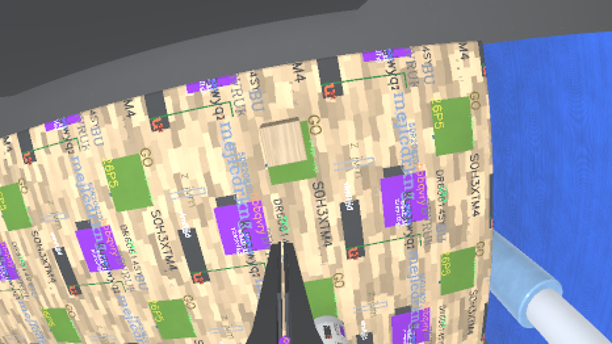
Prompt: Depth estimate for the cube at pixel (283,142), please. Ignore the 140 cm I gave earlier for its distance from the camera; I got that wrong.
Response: 37.8 cm

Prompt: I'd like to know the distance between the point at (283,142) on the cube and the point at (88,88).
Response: 95.7 cm

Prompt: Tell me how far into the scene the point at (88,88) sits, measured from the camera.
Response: 103.1 cm

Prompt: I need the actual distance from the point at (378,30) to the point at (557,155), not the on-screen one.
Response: 63.3 cm

